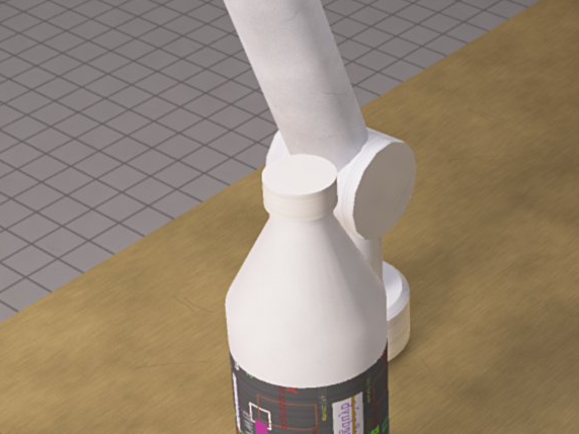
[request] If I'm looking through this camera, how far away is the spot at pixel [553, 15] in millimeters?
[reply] The depth at the spot at pixel [553, 15] is 1215 millimeters.
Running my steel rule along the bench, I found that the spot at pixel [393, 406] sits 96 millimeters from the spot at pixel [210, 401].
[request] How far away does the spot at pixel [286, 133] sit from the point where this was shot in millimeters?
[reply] The spot at pixel [286, 133] is at a depth of 810 millimeters.
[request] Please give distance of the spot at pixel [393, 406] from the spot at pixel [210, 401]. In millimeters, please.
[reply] Between the spot at pixel [393, 406] and the spot at pixel [210, 401], the distance is 96 millimeters.
